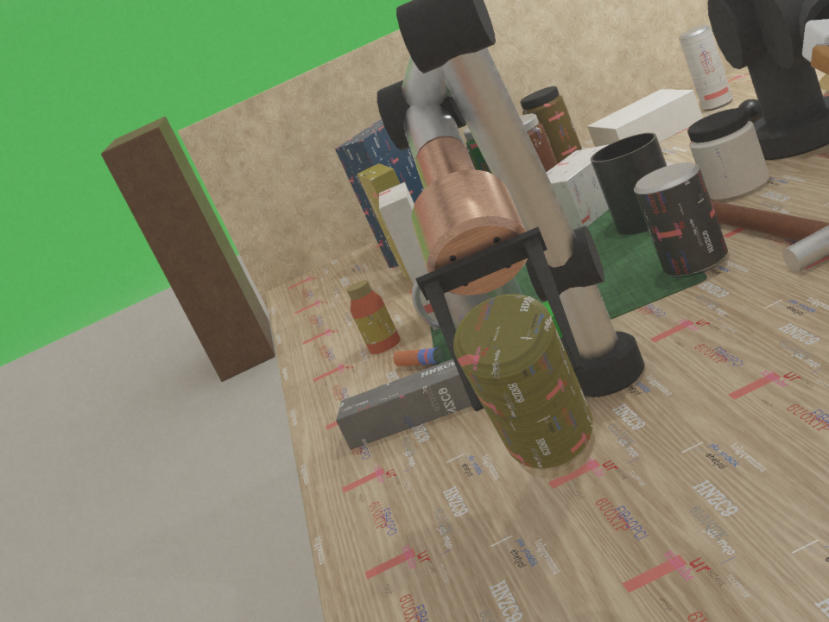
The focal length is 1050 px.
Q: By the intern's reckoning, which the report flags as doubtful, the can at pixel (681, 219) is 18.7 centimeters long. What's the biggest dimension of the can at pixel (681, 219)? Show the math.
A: Depth ≈ 115.9 cm
Edge pixels: (662, 167), (699, 273)
Span in pixels = sqrt((699 - 662)^2 + (273 - 167)^2) = 112 px
Physical span = depth * span in pixels / focal length = 115.9 * 112 / 1050 = 12.4 cm
